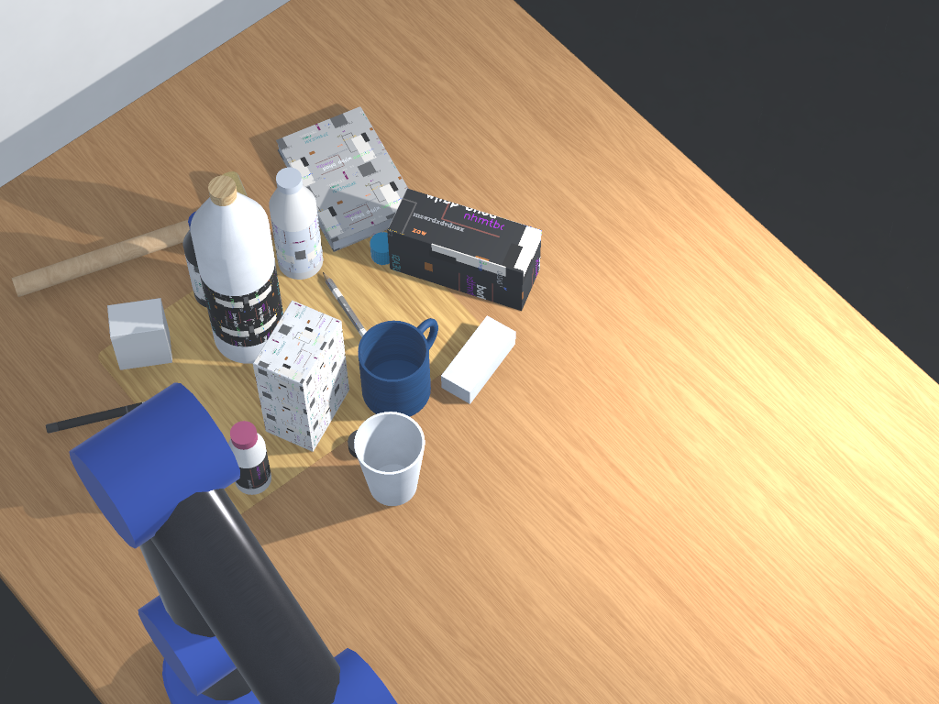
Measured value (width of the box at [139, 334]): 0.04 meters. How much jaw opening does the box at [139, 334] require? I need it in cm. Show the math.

Real size = 4.0 cm (your figure)
Answer: 4.0 cm
